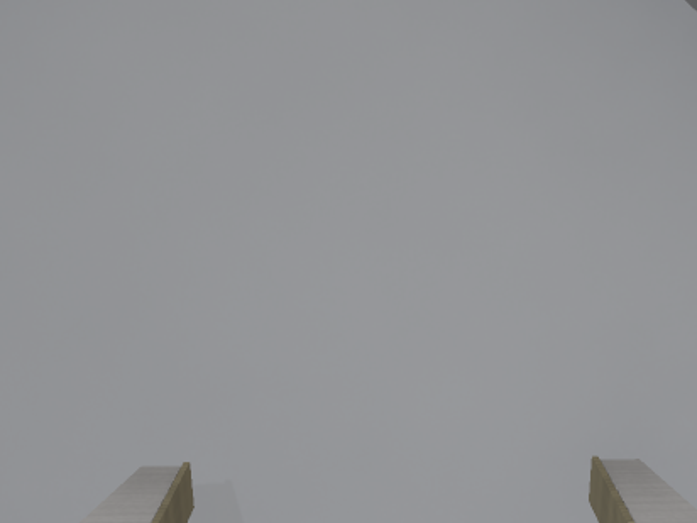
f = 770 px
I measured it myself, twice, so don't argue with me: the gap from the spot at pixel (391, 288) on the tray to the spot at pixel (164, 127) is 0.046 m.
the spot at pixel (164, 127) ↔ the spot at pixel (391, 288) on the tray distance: 0.046 m
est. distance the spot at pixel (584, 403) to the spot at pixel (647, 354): 0.012 m
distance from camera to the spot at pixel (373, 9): 0.126 m
